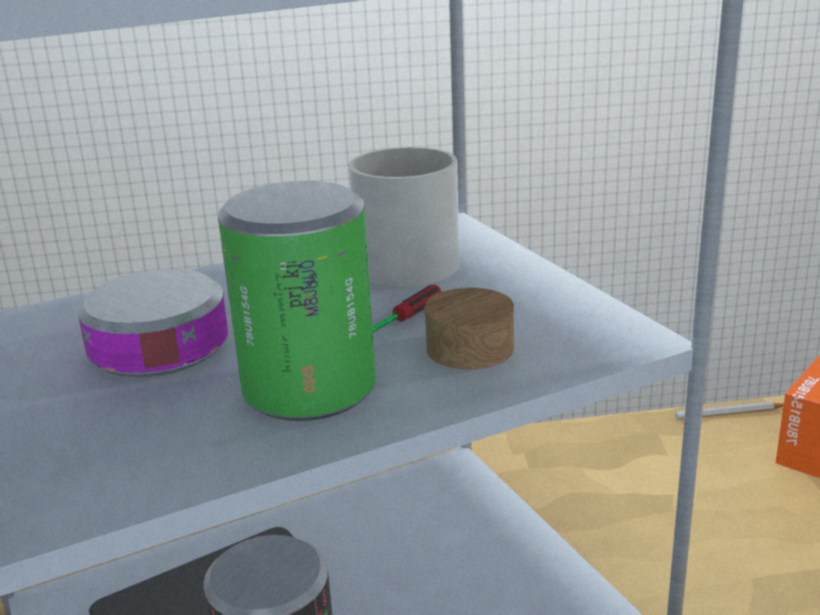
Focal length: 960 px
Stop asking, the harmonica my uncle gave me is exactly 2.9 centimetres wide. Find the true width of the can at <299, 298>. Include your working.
Depth ≈ 49.4 cm
Endpoints: (230, 307), (369, 293)
Size in pixels = √((369 - 230)² + (307 - 293)²) = 140 px
Actual size = depth · size in pixels / focal length = 49.4 · 140 / 960 = 7.2 cm
